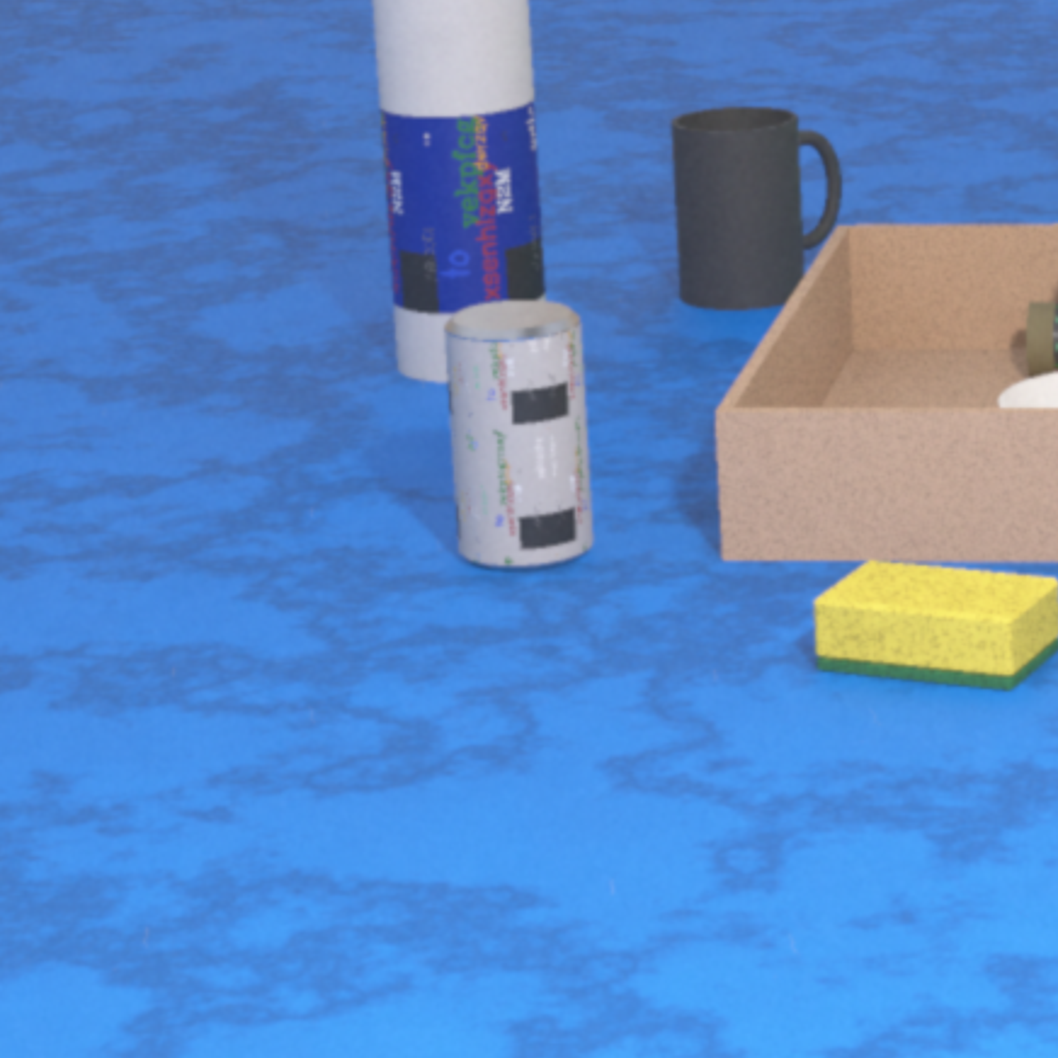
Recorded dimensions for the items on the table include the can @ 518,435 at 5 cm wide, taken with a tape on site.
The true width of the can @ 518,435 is 5 cm.
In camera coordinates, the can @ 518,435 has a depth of 155 cm.
